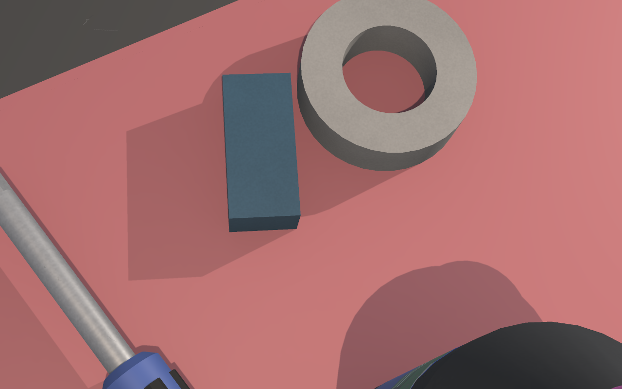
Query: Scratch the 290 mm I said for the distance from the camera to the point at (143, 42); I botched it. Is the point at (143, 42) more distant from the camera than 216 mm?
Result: yes
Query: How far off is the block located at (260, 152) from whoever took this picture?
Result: About 282 mm from the camera.
